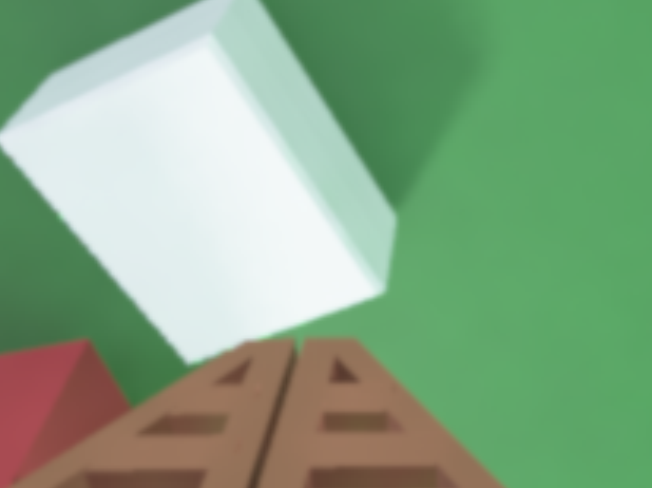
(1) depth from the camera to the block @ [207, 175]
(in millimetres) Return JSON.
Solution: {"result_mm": 172}
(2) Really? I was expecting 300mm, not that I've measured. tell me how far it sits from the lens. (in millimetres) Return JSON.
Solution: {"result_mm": 172}
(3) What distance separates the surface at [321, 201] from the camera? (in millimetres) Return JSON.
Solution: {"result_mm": 173}
